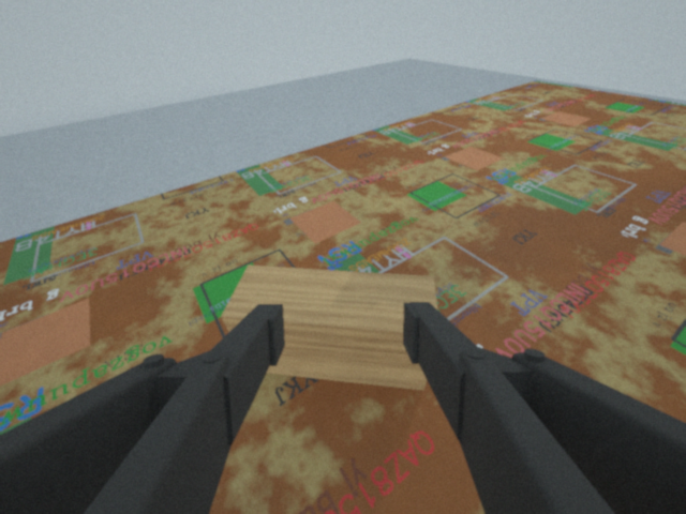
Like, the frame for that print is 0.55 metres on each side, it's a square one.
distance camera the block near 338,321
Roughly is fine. 0.17 metres
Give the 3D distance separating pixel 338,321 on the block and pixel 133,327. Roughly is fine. 0.2 metres
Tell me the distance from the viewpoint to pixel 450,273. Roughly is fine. 0.29 metres
